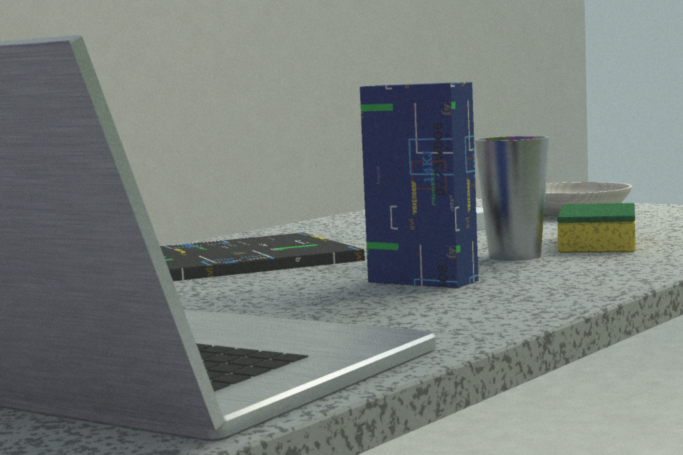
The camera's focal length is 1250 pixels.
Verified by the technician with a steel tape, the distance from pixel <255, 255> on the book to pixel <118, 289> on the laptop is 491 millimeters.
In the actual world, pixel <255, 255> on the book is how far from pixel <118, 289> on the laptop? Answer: 491 millimeters
